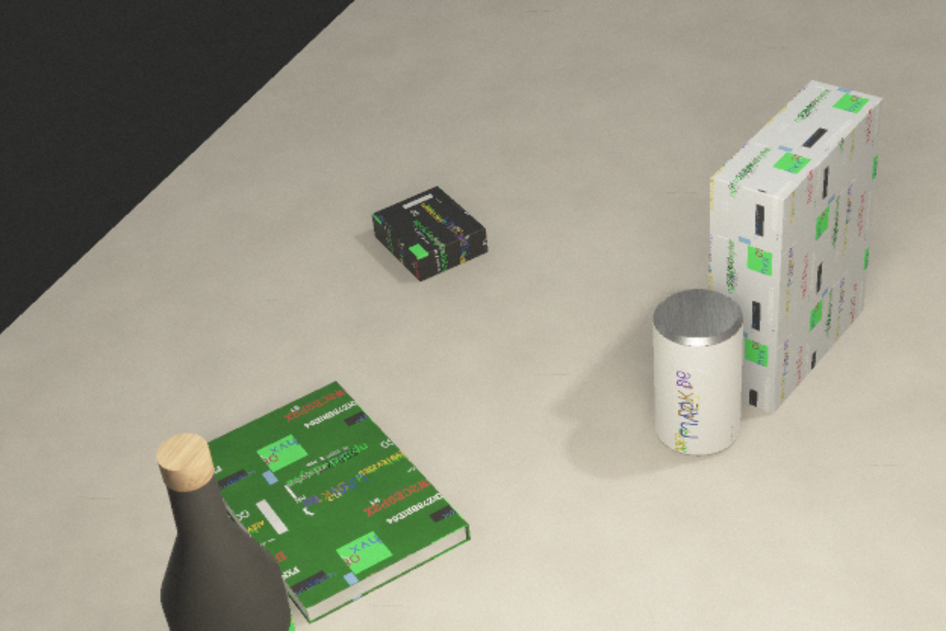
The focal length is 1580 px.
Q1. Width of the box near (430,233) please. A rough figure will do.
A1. 8 centimeters.

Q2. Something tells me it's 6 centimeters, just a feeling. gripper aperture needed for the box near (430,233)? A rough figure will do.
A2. 8 centimeters.

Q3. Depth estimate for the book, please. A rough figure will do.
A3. 125 centimeters.

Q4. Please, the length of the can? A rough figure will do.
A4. 13 centimeters.

